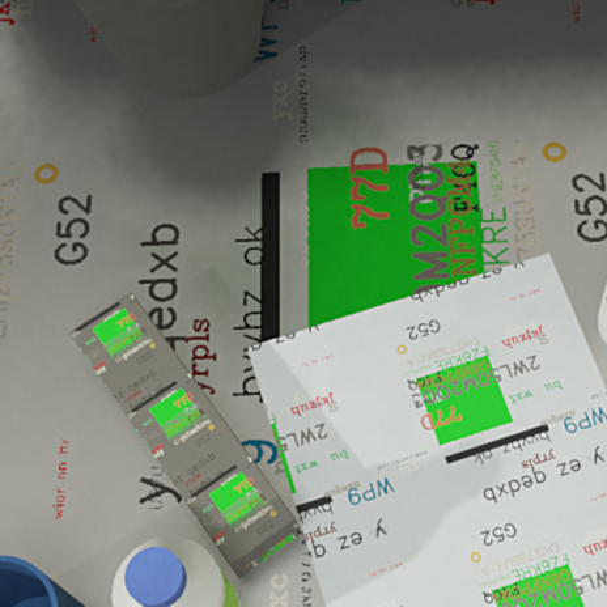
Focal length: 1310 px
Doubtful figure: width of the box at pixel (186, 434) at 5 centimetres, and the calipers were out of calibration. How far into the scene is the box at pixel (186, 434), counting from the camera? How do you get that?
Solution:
True size ≈ 4.6 cm
Edge pixels: (154, 454), (218, 410)
Size in the image = √((218 - 154)² + (454 - 410)²) = 78 px
Depth = focal length × true size / size in the image = 1310 × 4.6 / 78 = 77.3 cm
